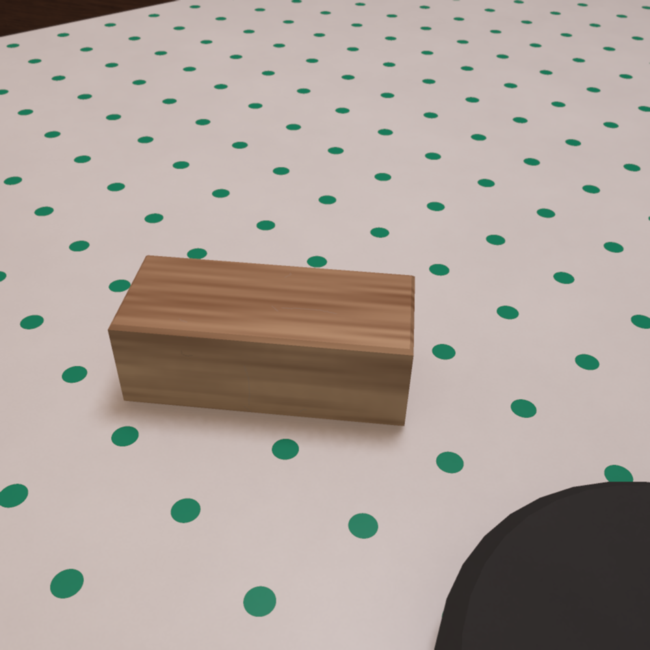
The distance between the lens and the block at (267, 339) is 20.9 cm.
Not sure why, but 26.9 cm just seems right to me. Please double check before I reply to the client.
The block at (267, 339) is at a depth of 20.9 cm.
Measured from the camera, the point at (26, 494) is 20.5 cm away.
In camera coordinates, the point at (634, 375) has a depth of 24.7 cm.
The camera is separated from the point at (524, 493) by 20.8 cm.
